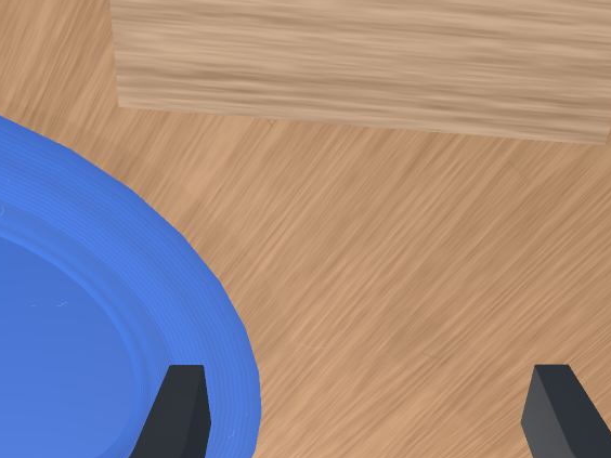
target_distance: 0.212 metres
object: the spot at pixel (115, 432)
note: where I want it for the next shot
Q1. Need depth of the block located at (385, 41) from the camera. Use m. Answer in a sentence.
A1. The depth of the block located at (385, 41) is 0.11 metres.

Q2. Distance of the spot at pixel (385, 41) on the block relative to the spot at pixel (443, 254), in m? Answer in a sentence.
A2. Measured point to point, the spot at pixel (385, 41) on the block and the spot at pixel (443, 254) are 0.093 metres apart.

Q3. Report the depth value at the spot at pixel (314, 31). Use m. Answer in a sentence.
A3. The spot at pixel (314, 31) is at a depth of 0.109 metres.

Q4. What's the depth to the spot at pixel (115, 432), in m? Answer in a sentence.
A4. Measured from the camera, the spot at pixel (115, 432) is 0.225 metres away.

